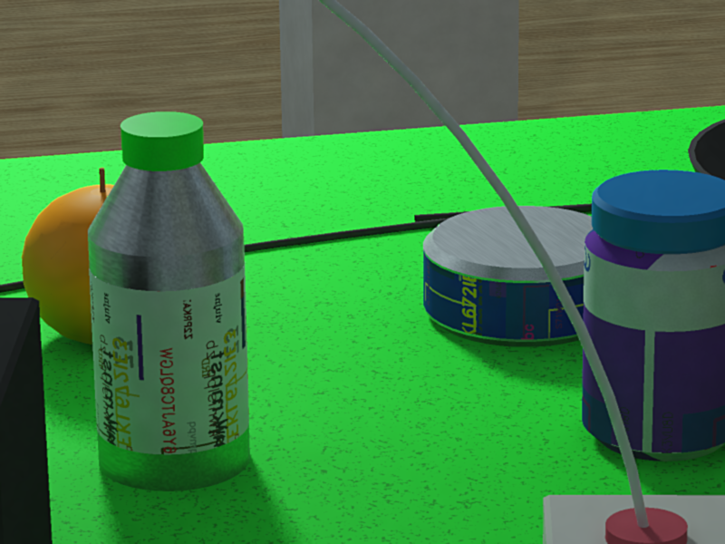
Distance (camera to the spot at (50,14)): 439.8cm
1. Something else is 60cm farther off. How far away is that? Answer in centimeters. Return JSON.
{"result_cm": 499.8}
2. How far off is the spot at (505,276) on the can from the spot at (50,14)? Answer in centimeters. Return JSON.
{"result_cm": 326.3}
